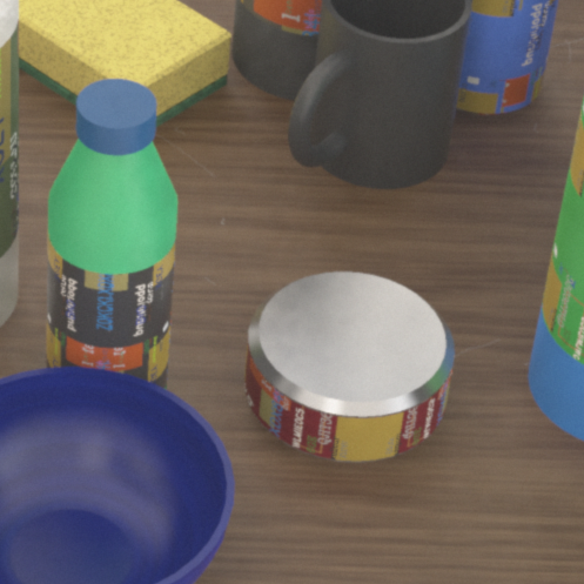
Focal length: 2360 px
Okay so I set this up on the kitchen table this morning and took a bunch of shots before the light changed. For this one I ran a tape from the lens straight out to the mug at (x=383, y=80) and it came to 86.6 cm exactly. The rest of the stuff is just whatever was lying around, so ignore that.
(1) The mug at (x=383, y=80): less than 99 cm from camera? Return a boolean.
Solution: True
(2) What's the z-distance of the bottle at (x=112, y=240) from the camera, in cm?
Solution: 73.7 cm
